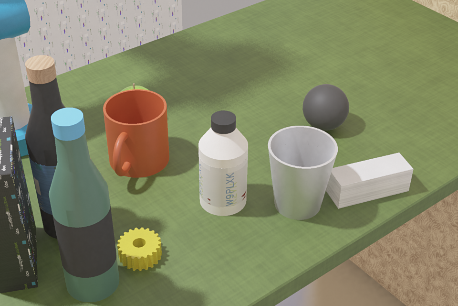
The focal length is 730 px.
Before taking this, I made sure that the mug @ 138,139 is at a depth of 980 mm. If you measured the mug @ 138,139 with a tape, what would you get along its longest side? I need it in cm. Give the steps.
Distance ≈ 98.0 cm (from the question)
Endpoints: (132, 89), (142, 177)
Size in the image = √((142 − 132)² + (177 − 89)²) = 89 px
Actual size = distance × size in the image / focal length = 98.0 × 89 / 730 = 11.9 cm
